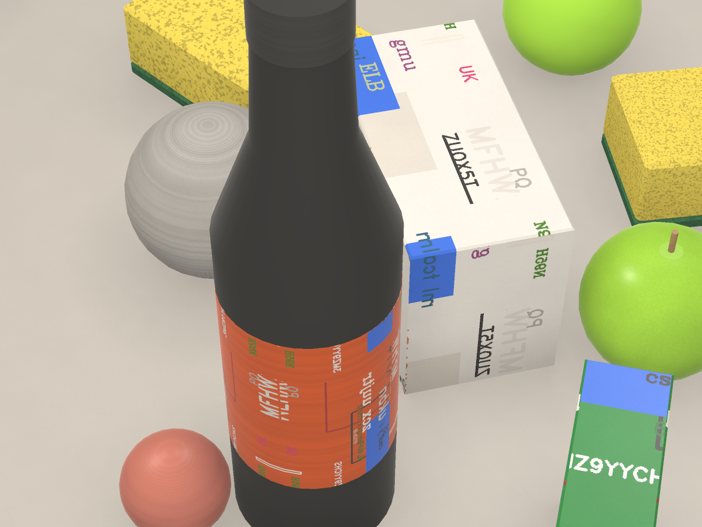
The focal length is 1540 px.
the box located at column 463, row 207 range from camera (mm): 564
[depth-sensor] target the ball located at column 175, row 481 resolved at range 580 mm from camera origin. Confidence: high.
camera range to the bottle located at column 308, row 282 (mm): 492
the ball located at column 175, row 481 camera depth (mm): 580
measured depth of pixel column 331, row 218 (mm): 484
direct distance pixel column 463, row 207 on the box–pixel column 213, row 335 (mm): 136
